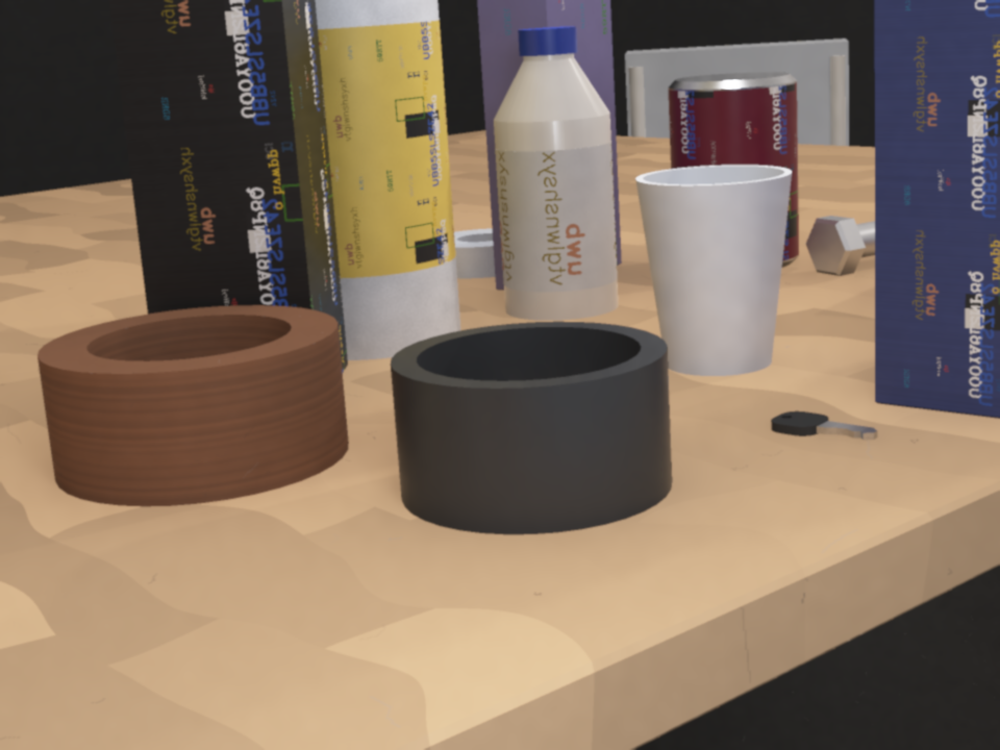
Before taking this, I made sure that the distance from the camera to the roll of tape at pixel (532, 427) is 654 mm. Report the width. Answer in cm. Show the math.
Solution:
Distance ~ 65.4 cm (from the question)
Opposite edges: (396, 434), (669, 422)
Size in the image = sqrt((669 - 396)**2 + (434 - 422)**2) = 273 px
Focal length ~ 1500 px
Physical size = distance * size in the image / focal length = 65.4 * 273 / 1500 = 11.9 cm
